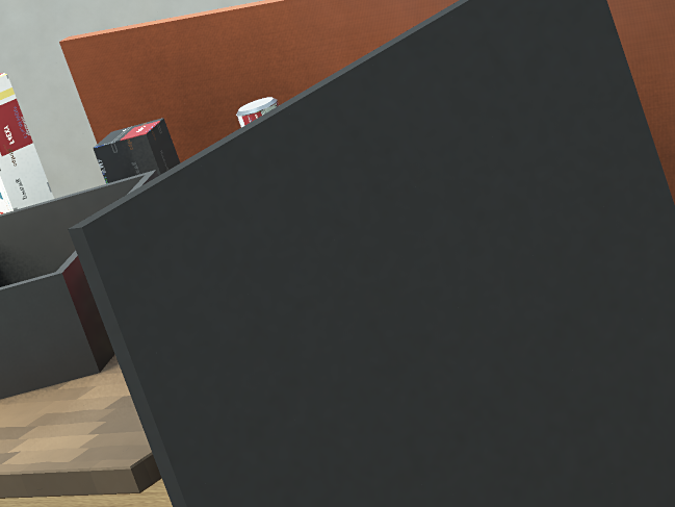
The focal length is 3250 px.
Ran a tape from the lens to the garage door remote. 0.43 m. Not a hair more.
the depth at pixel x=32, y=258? Somewhere near 3.95 m.
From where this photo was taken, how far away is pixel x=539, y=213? Around 3.56 m.
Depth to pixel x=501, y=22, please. 3.54 m.
